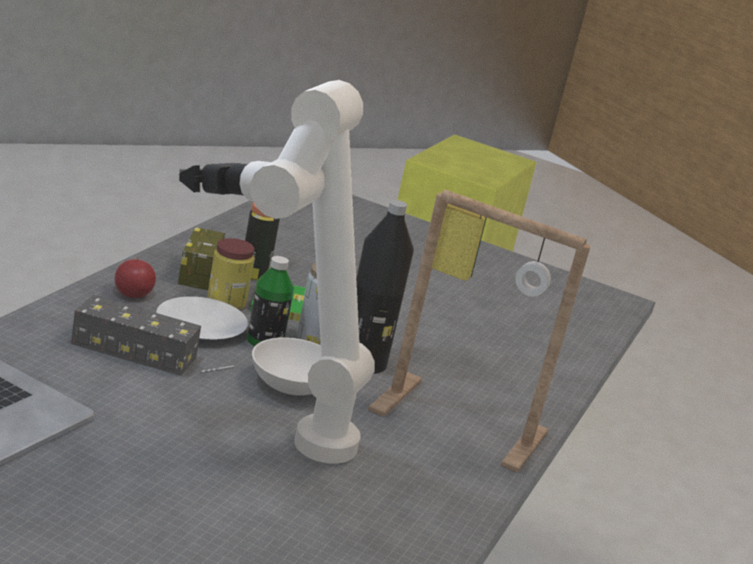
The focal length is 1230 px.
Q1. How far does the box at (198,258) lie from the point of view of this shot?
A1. 2.32 meters

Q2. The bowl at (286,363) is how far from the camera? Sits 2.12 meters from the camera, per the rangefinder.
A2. 2.12 meters

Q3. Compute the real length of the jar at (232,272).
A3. 0.12 meters

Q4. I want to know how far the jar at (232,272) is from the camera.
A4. 2.24 meters

